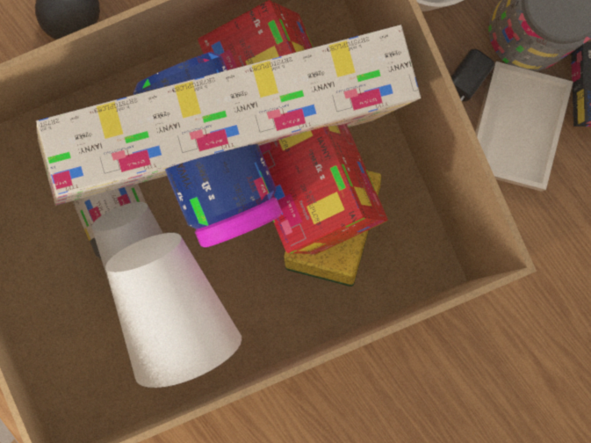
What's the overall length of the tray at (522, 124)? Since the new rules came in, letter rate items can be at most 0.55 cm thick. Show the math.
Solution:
Depth ≈ 141.5 cm
Edges: (505, 181), (533, 71)
Size in the image = sqrt((533 - 505)^2 + (181 - 71)^2) = 114 px
Focal length ≈ 1610 px
Actual size = depth * size in the image / focal length = 141.5 * 114 / 1610 = 10.0 cm
